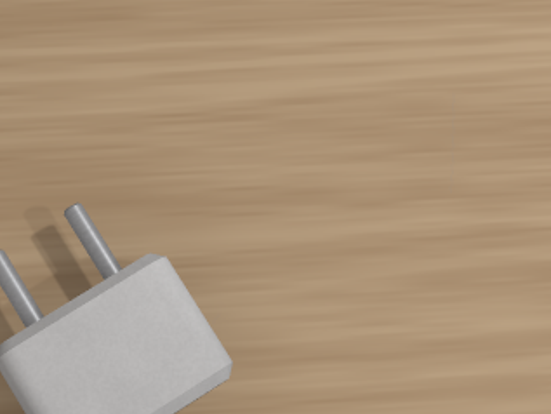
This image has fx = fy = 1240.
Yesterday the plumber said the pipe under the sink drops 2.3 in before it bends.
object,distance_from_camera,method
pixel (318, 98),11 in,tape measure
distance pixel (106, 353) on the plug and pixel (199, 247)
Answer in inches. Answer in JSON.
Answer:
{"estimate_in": 1.4}
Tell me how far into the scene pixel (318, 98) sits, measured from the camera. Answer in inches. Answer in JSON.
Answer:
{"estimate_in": 11}
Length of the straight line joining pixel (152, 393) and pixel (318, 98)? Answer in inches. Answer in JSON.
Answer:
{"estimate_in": 3.1}
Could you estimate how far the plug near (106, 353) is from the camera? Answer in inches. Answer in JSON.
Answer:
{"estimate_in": 9.6}
